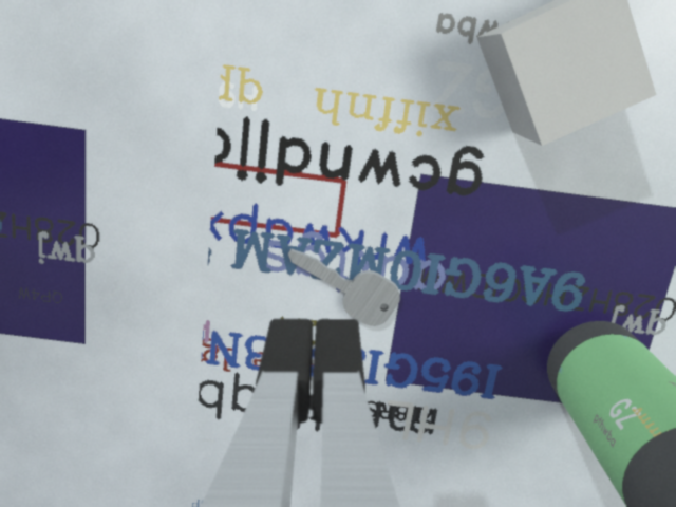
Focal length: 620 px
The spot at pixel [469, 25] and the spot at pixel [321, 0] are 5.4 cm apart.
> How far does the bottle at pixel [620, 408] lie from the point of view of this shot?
The depth is 20.4 cm.
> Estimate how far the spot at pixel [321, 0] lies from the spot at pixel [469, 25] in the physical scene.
I'll go with the given 5.4 cm.
